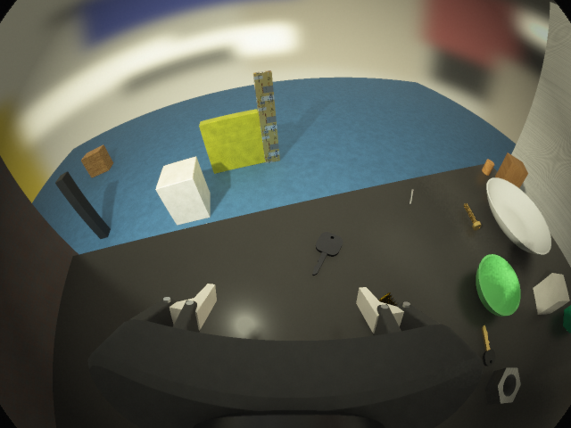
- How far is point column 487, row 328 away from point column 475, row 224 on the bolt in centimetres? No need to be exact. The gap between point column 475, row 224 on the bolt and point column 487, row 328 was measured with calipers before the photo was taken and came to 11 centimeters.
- 11 centimeters
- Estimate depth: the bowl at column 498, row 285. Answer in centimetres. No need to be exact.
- 12 centimeters
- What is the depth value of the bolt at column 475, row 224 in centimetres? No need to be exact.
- 16 centimeters
